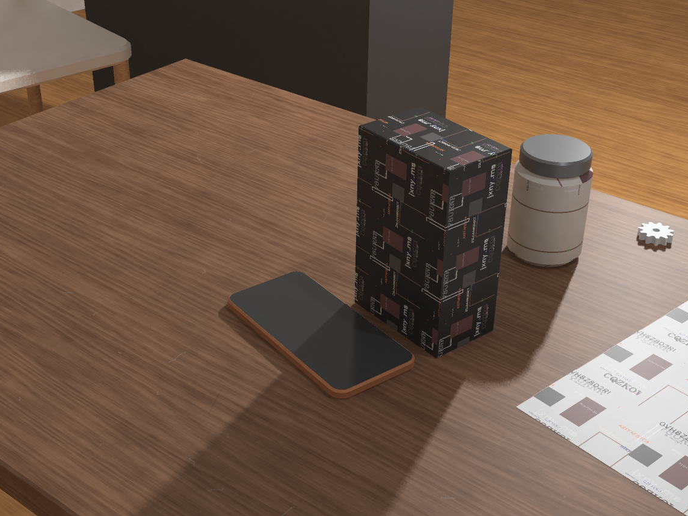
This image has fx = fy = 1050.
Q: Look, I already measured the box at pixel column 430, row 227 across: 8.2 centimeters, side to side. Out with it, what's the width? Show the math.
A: True span = 8.2 cm, as given
Answer: 8.2 cm
